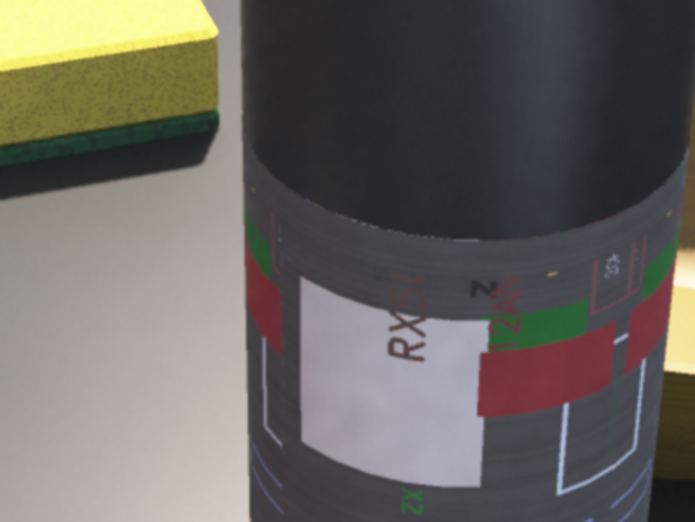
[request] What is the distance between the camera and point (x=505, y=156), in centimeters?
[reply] 35.5
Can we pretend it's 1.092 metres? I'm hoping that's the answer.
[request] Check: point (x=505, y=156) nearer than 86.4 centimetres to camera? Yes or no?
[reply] yes
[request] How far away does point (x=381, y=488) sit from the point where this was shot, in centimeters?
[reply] 39.7
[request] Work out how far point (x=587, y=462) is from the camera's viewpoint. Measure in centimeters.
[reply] 39.9
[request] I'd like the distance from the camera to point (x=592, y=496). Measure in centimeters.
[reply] 40.5
